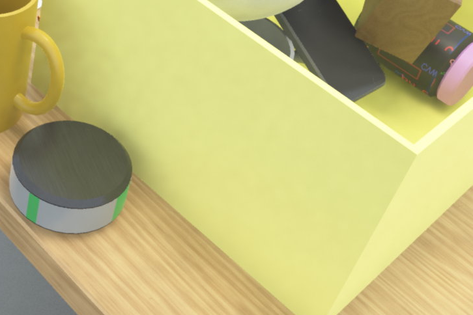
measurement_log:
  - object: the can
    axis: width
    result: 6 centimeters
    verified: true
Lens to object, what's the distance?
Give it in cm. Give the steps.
Real size ≈ 6.0 cm (your figure)
Endpoints: (11, 167), (128, 186)
Size in the image = √((128 − 11)² + (186 − 167)²) = 119 px
Focal length ≈ 840 px
Depth = focal length × real size ÷ size in the image = 840 × 6.0 ÷ 119 = 42.4 cm
